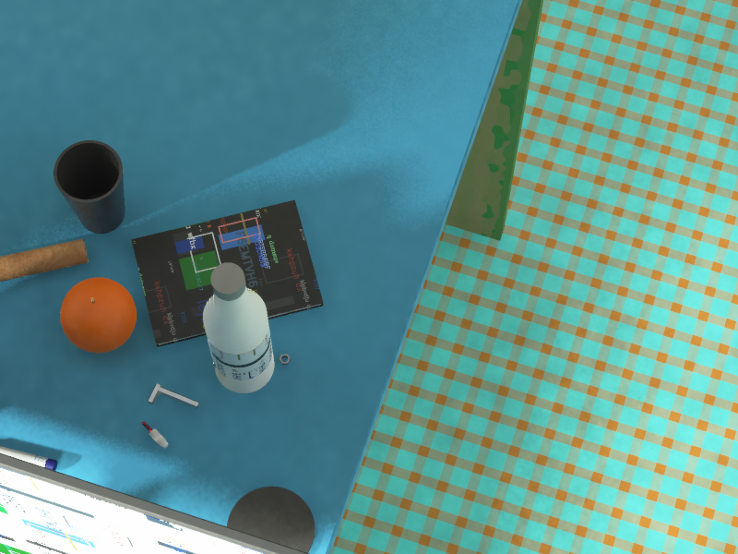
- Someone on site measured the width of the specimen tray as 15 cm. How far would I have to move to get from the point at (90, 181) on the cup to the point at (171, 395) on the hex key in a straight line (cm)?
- 24 cm
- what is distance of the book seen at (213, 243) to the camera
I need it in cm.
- 184 cm
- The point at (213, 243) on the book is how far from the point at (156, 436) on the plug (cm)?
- 21 cm
